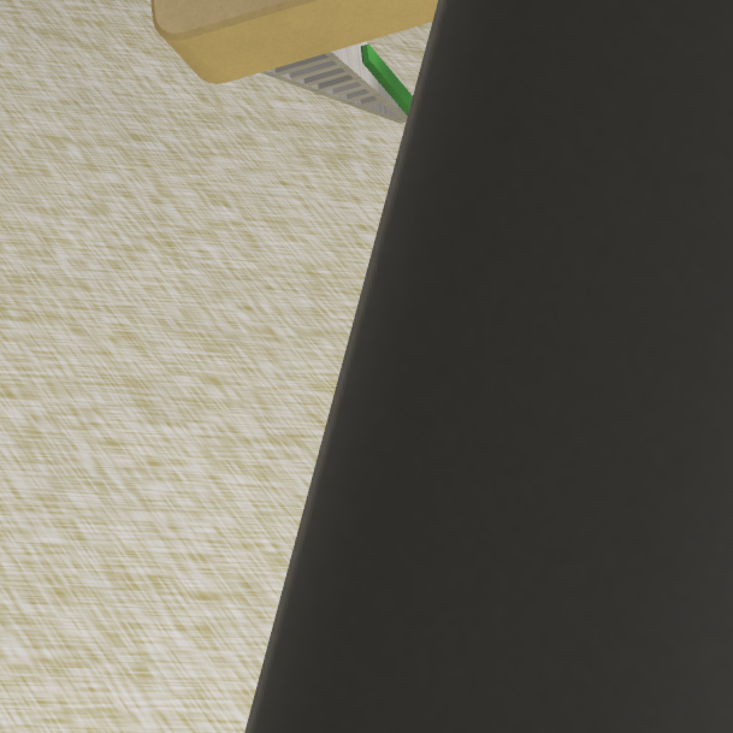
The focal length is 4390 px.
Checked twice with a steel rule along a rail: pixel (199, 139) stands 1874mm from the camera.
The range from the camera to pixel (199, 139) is 1874mm.
